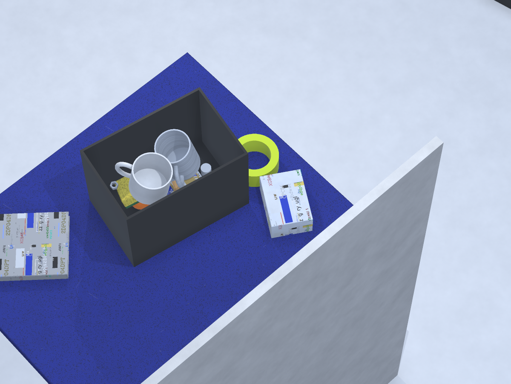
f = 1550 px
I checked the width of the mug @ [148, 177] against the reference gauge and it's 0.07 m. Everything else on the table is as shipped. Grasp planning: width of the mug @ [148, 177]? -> 0.07 m.
